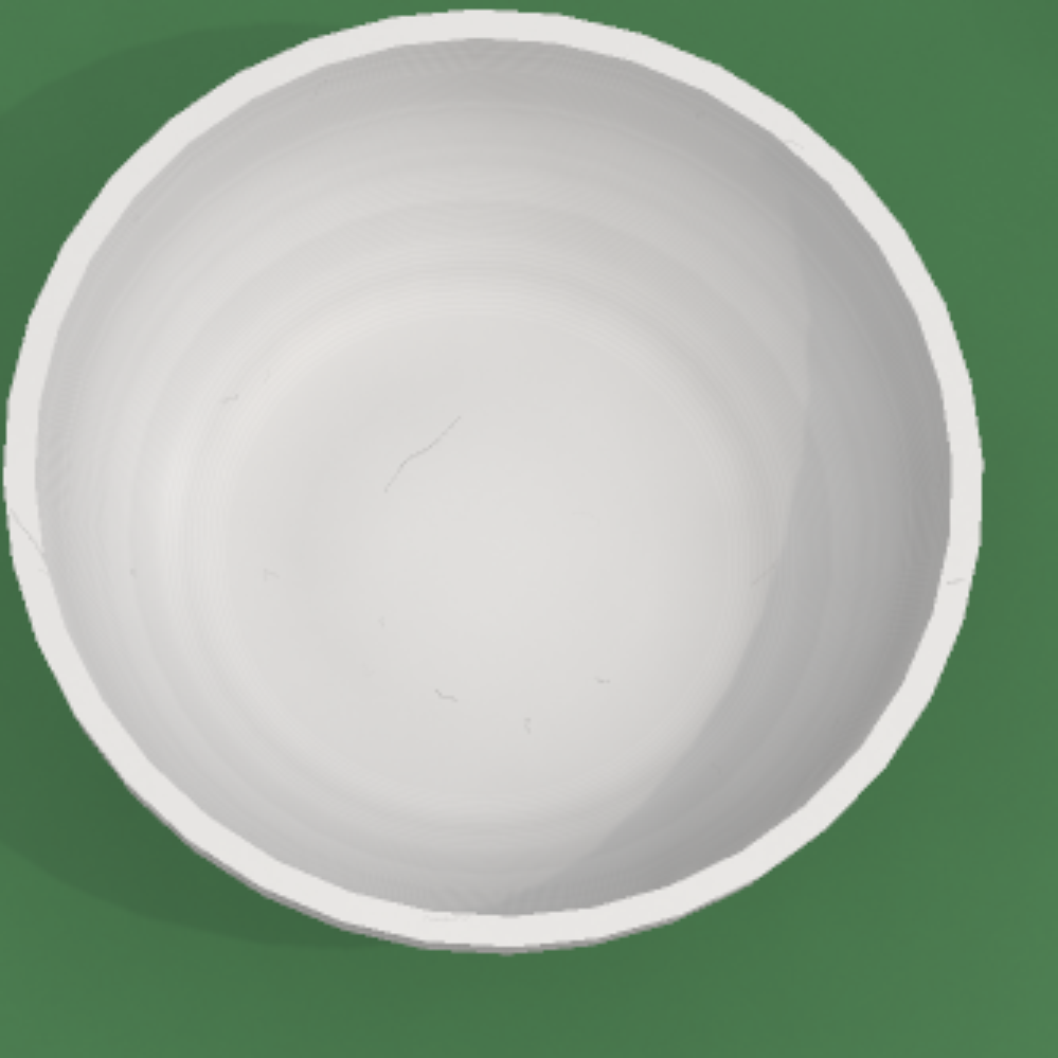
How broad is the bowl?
about 3.7 inches
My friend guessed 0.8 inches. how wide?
about 3.7 inches
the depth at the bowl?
about 33.7 inches
